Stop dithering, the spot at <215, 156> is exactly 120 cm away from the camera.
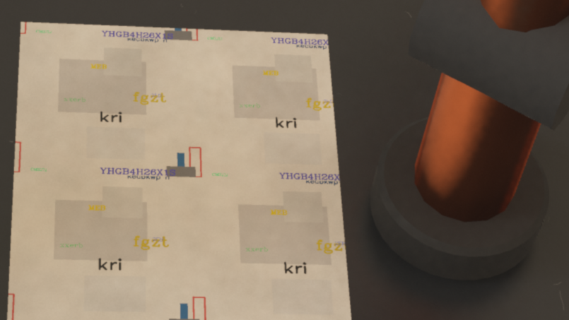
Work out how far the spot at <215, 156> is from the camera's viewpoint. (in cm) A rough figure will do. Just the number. 120
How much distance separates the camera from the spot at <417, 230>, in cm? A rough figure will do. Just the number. 114
